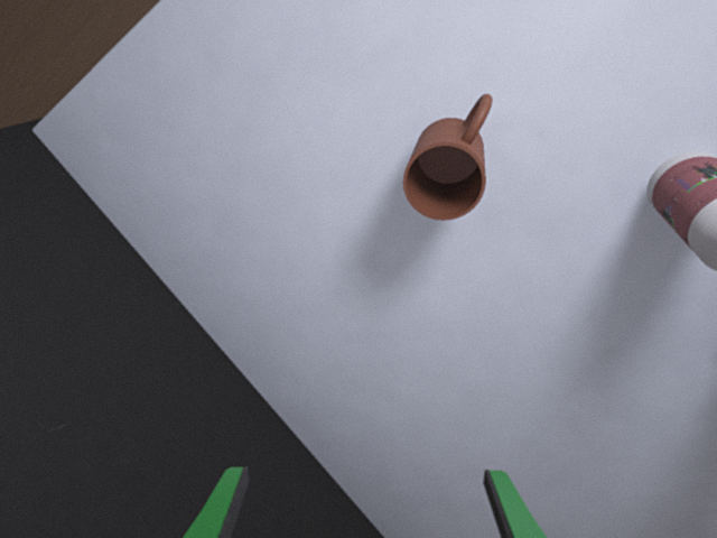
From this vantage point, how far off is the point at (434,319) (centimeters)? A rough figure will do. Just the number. 55
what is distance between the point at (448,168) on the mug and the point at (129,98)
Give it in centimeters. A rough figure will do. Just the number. 38
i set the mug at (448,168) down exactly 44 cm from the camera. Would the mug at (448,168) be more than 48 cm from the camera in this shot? No
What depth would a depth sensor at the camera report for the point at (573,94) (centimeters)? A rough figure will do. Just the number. 38
